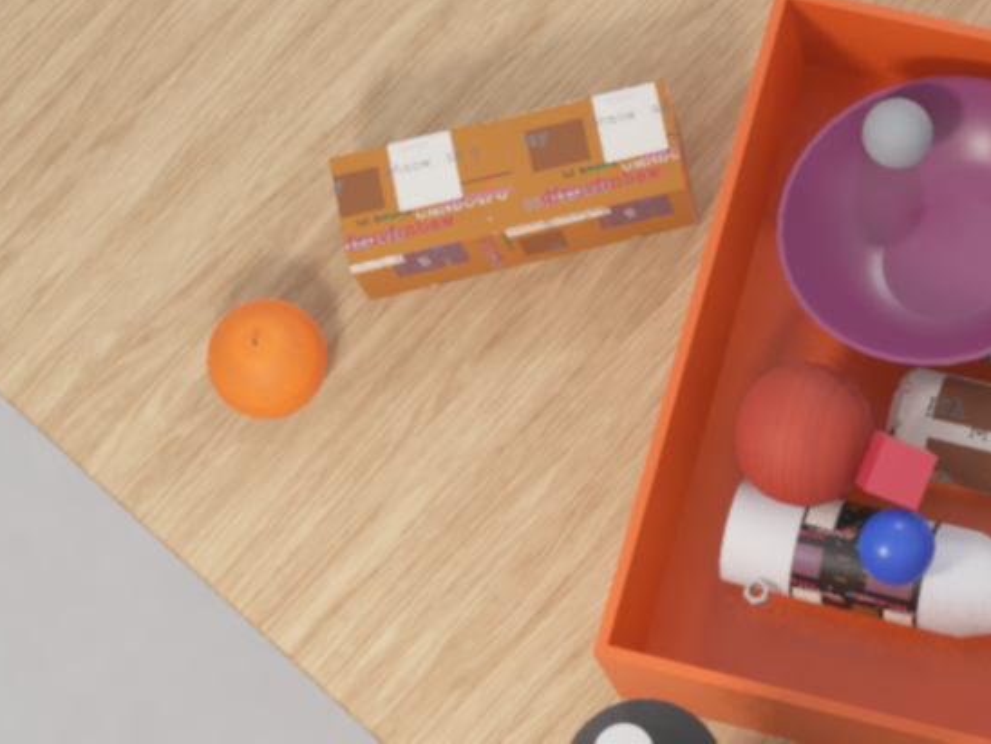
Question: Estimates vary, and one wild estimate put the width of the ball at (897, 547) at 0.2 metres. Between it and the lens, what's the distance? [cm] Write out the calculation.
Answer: Actual size ≈ 4.1 cm
Edge pixels: (859, 546), (934, 546)
Size in pixels = 934 − 859 = 75 px
Focal length ≈ 4750 px
Distance from the camera = focal length × actual size / size in pixels = 4750 × 4.1 / 75 = 259.7 cm
